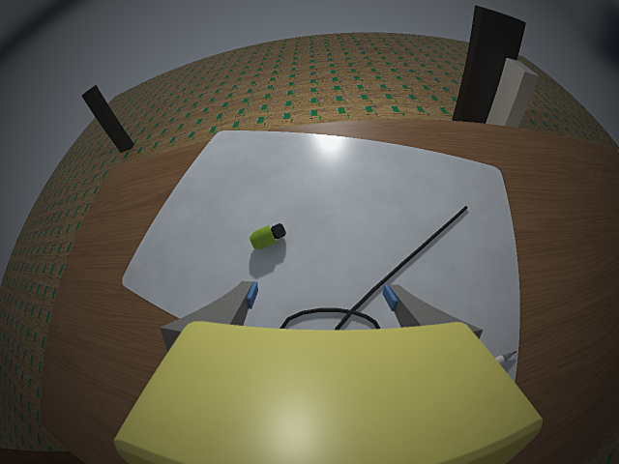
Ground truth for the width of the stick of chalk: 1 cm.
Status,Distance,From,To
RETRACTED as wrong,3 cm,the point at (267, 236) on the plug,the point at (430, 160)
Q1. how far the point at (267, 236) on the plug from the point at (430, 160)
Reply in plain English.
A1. About 25 cm apart.

